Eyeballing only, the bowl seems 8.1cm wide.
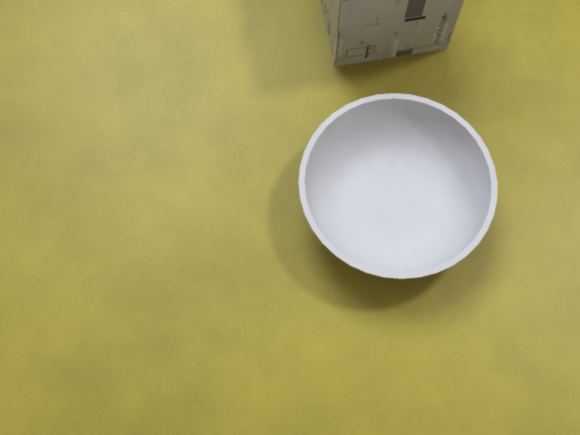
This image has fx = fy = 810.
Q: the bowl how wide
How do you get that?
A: Depth ≈ 40.4 cm
Edges: (299, 186), (497, 186)
Size in the image = 497 - 299 = 198 px
True size = depth · size in the image / focal length = 40.4 · 198 / 810 = 9.9 cm
